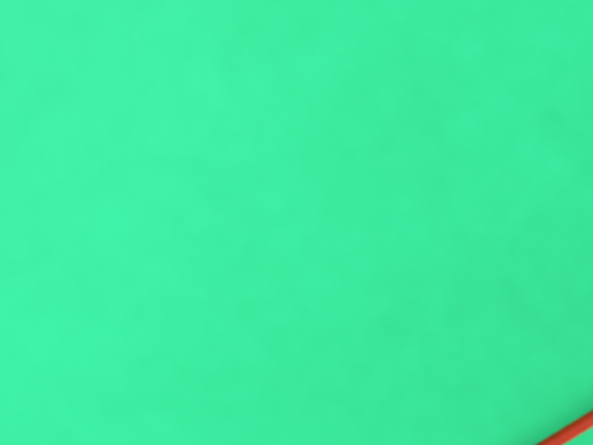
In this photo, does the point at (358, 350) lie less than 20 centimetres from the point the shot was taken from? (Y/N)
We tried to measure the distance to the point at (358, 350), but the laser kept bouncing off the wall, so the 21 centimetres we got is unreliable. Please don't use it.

N

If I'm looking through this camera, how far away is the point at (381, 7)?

20 centimetres

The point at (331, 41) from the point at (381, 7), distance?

1.2 centimetres

